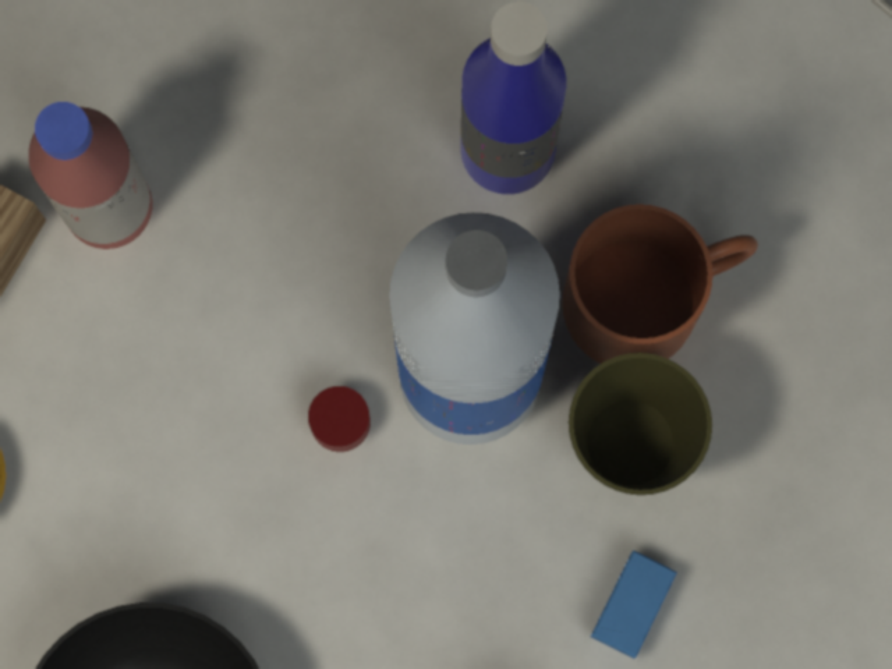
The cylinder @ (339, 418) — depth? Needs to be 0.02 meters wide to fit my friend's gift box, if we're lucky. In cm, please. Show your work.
Physical size ≈ 3.7 cm
Edge pixels: (308, 418), (370, 418)
Size in pixels = 370 − 308 = 62 px
Focal length ≈ 2250 px
Distance = focal length × physical size / size in pixels = 2250 × 3.7 / 62 = 134.3 cm
